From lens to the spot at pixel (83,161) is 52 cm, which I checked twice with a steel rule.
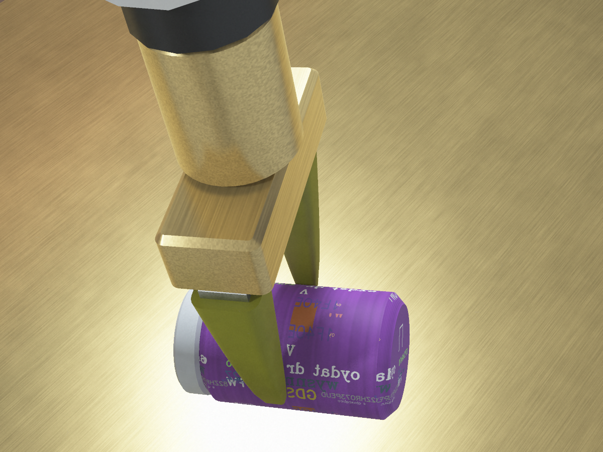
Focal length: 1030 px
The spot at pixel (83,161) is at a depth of 52 cm.
